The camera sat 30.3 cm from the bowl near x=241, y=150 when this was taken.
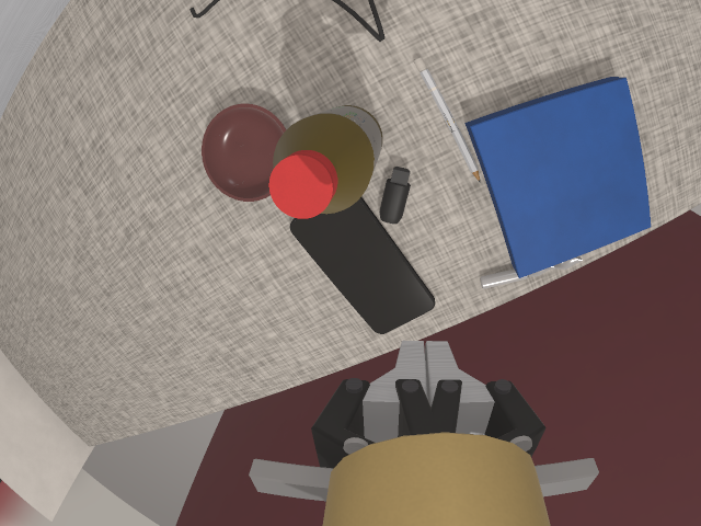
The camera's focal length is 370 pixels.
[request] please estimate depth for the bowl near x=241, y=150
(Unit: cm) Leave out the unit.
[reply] 30.3
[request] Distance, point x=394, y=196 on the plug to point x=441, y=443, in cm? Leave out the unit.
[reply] 24.8
